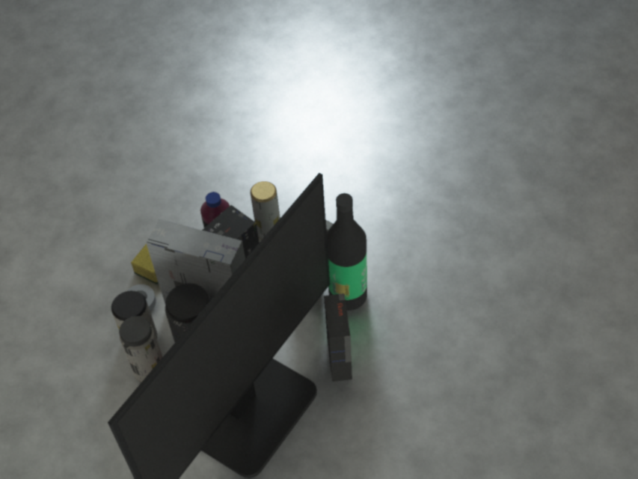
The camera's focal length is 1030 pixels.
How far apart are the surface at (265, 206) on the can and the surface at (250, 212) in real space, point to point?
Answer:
about 0.14 metres
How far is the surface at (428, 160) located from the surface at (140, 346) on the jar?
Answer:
about 0.77 metres
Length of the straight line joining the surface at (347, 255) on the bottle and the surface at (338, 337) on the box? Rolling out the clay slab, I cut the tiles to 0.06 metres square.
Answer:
about 0.16 metres
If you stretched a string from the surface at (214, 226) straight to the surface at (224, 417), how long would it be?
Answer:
about 0.38 metres
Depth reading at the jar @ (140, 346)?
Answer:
about 1.82 metres
